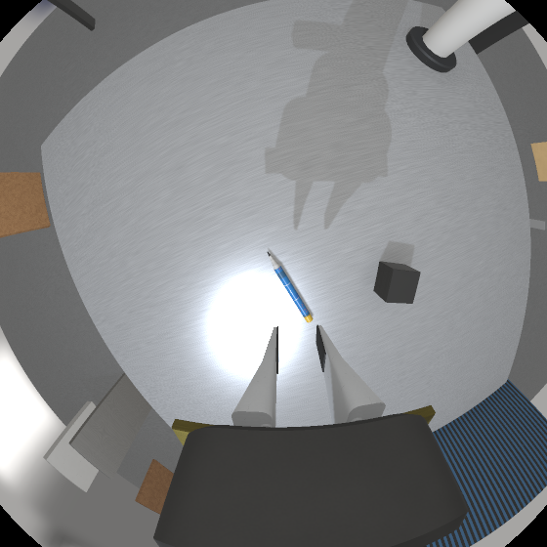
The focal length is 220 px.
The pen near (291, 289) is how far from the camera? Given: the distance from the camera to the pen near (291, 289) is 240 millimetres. 240 millimetres.
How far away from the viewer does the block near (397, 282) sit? The camera is 205 millimetres from the block near (397, 282).
